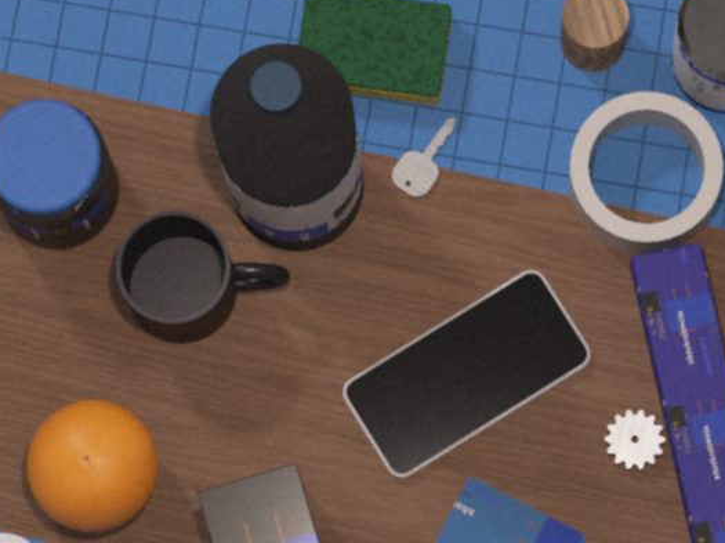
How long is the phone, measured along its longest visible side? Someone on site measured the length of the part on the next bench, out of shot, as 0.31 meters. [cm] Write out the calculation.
Distance from the camera ≈ 293.2 cm
Endpoints: (368, 435), (565, 312)
Size in the image = √((565 − 368)² + (435 − 312)²) = 232 px
Focal length ≈ 4490 px
True size = distance from the camera × size in the image ÷ focal length = 293.2 × 232 ÷ 4490 = 15.1 cm
